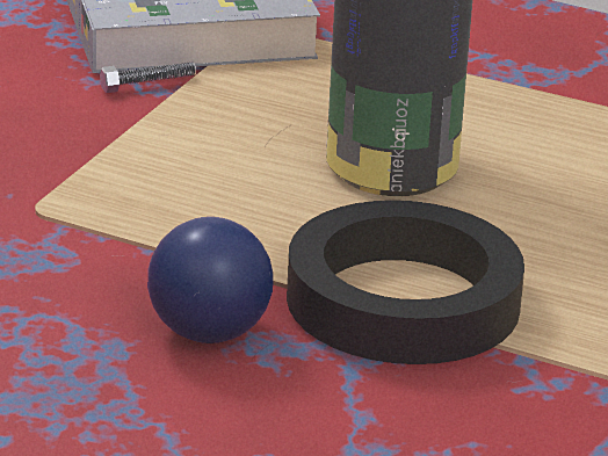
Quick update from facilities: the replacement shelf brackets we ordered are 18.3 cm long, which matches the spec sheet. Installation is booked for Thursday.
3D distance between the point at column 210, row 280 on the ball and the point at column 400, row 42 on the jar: 18.1 cm.
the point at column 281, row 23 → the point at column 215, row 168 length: 14 cm.
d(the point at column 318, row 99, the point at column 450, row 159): 12 cm.
